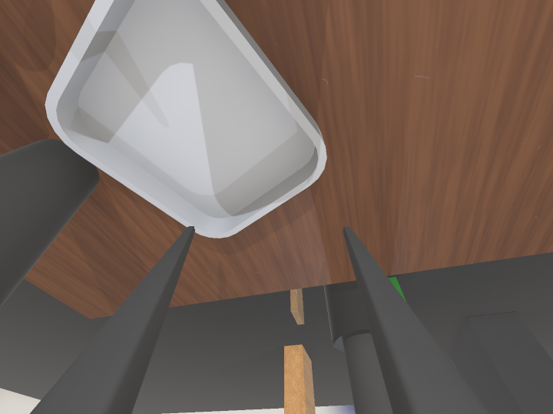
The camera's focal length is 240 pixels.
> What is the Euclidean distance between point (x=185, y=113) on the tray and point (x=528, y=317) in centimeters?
259.1
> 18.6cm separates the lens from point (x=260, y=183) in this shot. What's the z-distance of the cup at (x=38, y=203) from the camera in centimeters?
13.6
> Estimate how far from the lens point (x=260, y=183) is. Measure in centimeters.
18.6
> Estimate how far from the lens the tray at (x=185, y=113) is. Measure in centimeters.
15.3
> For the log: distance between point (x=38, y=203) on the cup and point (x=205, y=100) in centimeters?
11.2
